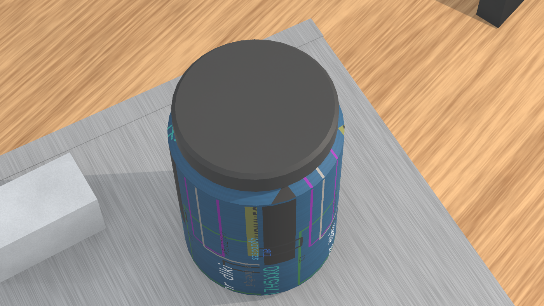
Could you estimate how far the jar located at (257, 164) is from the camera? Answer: Approximately 48.2 cm
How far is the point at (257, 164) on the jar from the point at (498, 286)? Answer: Approximately 18.1 cm
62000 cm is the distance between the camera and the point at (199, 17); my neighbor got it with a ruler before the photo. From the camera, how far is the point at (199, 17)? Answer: Roughly 196.5 cm. The 62000 cm figure must have the wrong number or unit.
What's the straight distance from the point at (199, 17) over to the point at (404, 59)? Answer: Approximately 37.8 cm
